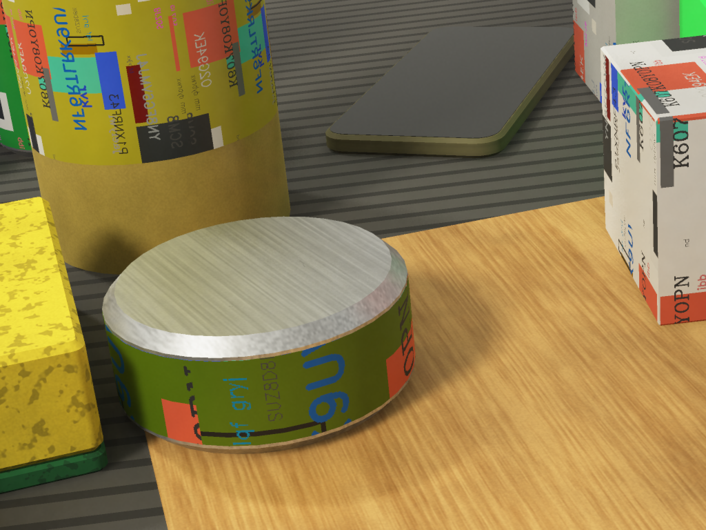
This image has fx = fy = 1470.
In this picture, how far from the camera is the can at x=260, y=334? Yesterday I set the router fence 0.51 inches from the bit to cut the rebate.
Around 14.7 inches.
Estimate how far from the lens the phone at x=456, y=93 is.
The camera is 24.3 inches from the phone at x=456, y=93.
